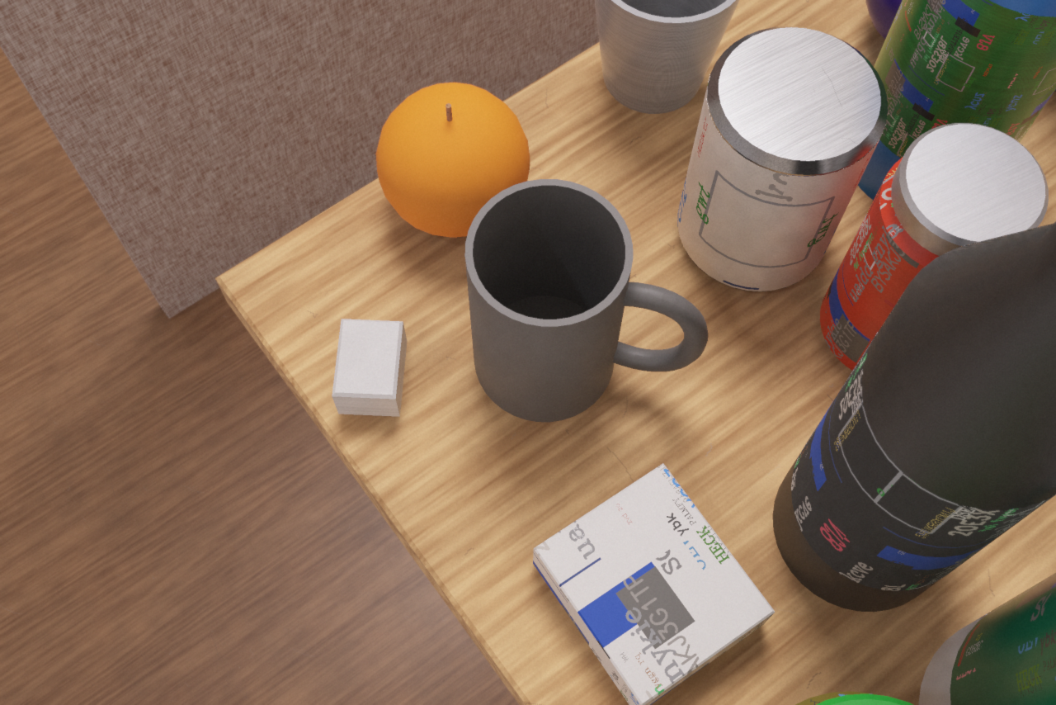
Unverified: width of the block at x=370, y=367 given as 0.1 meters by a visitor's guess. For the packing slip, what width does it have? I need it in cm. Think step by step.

Distance from the camera ~ 52.9 cm
Edge pixels: (335, 364), (404, 370)
Size in the image = sqrt((404 - 335)**2 + (370 - 364)**2) = 69 px
Focal length ~ 1200 px
Physical size = distance from the camera * size in the image / focal length = 52.9 * 69 / 1200 = 3.0 cm
